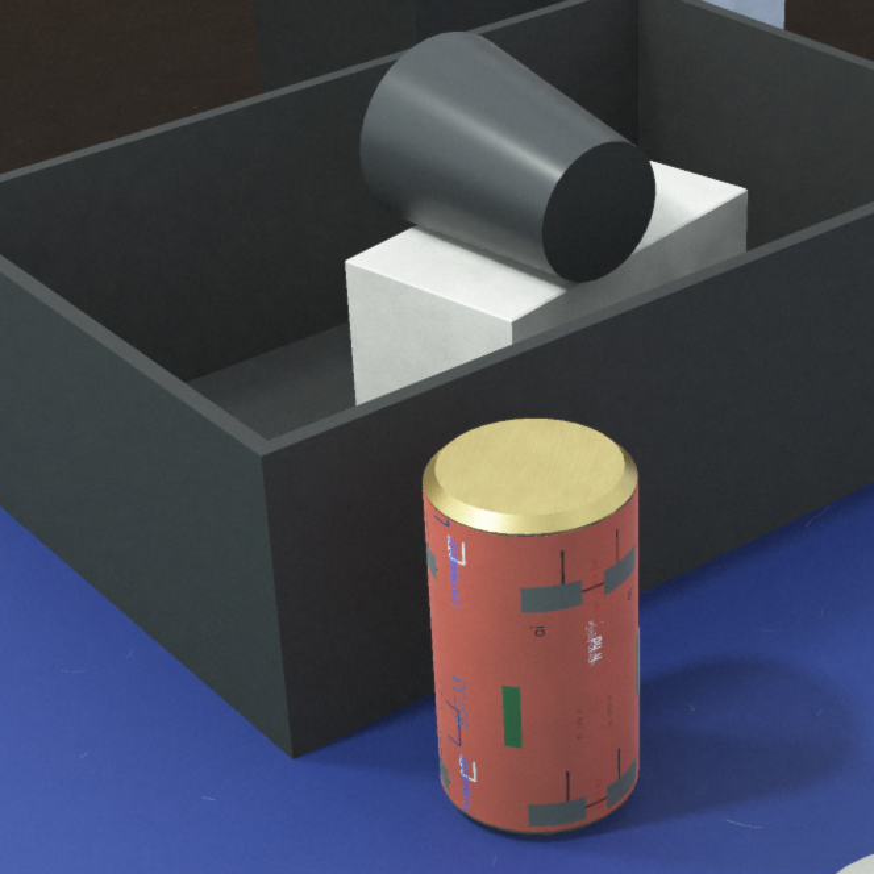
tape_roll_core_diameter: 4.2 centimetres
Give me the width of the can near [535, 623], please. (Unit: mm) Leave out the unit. 64
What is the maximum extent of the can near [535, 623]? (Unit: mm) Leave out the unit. 133
